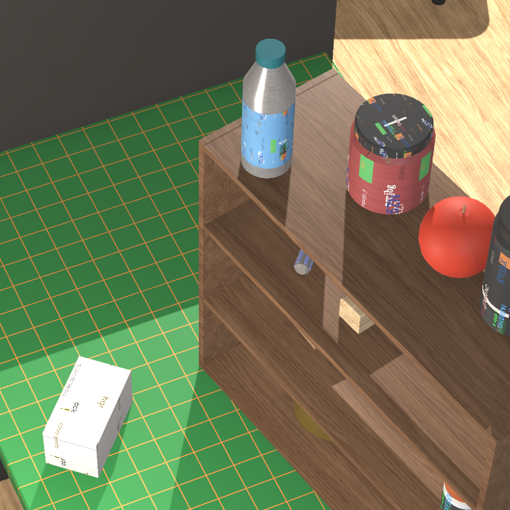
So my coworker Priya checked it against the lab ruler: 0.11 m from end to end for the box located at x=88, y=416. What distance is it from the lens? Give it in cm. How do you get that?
Real size = 11.0 cm (from the question)
Edge pixels: (64, 467), (110, 365)
Size in pixels = sqrt((110 - 64)^2 + (467 - 365)^2) = 112 px
Focal length ≈ 2060 px
Distance from the camera = focal length * real size / size in pixels = 2060 * 11.0 / 112 = 202.3 cm
